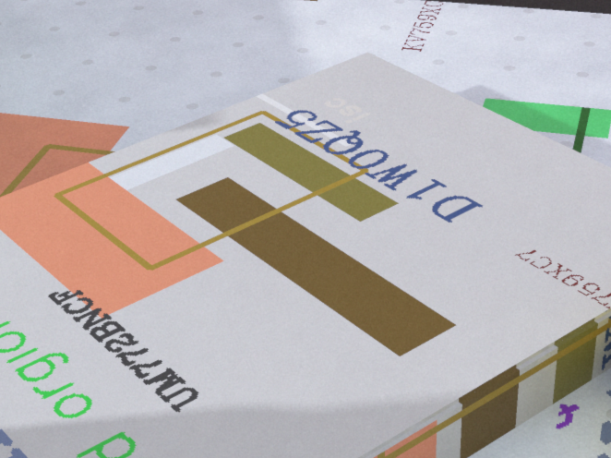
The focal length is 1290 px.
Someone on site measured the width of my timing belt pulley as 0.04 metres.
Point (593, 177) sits 0.32 metres from the camera.
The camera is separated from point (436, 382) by 0.26 metres.
